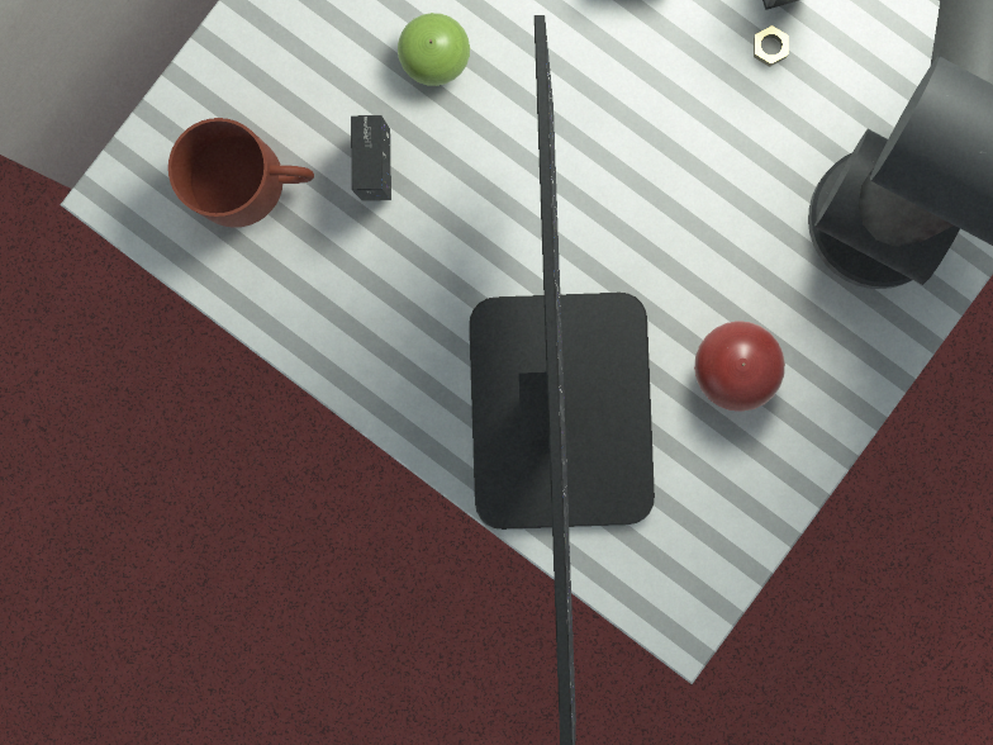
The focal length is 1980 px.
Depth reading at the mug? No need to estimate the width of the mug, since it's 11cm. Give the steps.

Physical span = 11.0 cm (as stated)
Opposite edges: (176, 139), (274, 205)
Apparent span = sqrt((274 - 176)**2 + (205 - 139)**2) = 118 px
Depth = focal length * physical span / apparent span = 1980 * 11.0 / 118 = 184.6 cm
